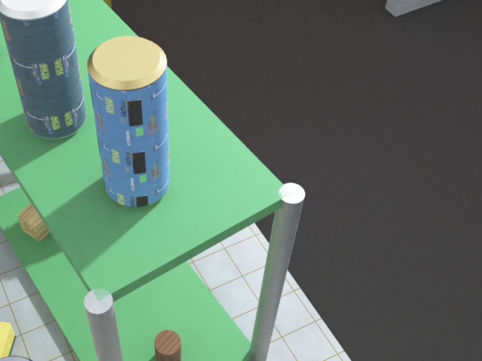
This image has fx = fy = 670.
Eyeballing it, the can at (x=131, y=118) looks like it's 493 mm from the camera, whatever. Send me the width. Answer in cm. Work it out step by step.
Distance ≈ 46.6 cm
Endpoints: (95, 127), (167, 116)
Span in pixels = √((167 − 95)² + (127 − 116)²) = 73 px
Real span = distance × span in pixels ÷ focal length = 46.6 × 73 ÷ 670 = 5.1 cm
